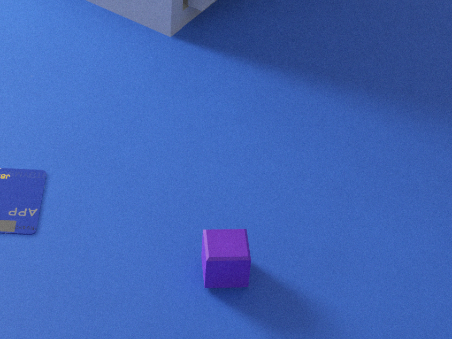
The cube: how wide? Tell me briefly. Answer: 26 millimeters or so.
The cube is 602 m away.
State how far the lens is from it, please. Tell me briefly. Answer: 602 m can't be right. It looks like about 602 millimeters.
